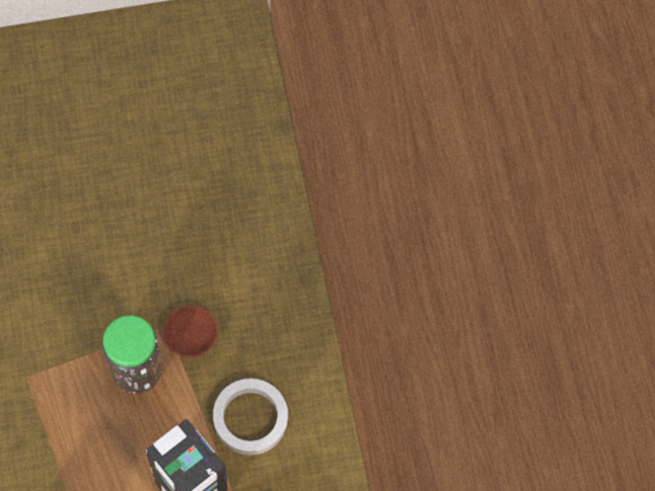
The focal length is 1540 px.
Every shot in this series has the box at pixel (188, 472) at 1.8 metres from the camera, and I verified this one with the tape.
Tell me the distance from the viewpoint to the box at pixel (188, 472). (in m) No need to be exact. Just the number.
1.8
